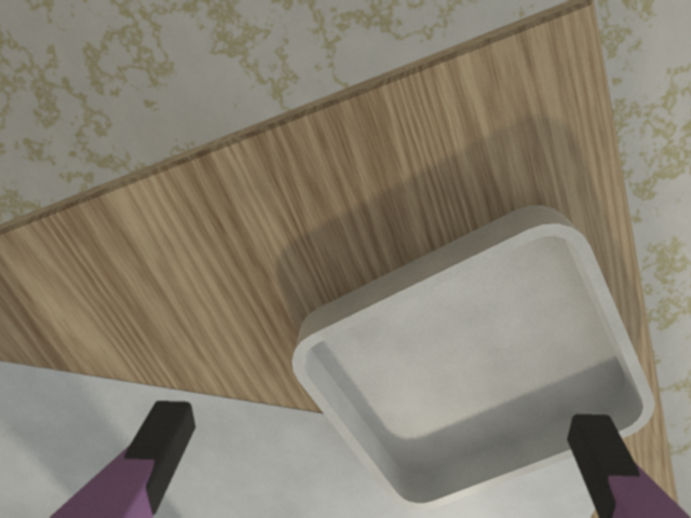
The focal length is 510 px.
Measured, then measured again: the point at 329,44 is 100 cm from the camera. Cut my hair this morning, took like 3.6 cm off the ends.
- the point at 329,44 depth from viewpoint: 100 cm.
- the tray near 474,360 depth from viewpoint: 24 cm.
